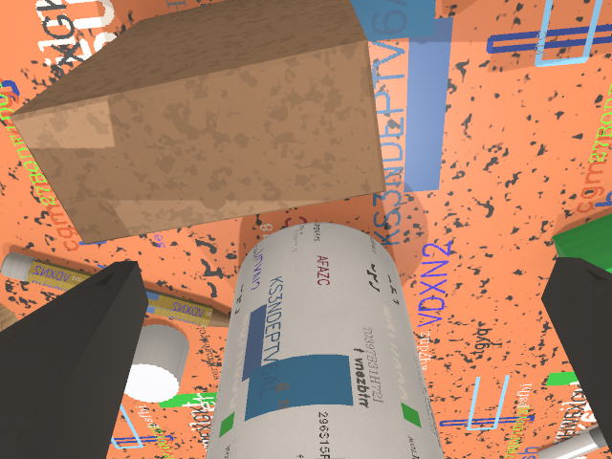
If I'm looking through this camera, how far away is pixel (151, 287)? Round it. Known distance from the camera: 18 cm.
18 cm

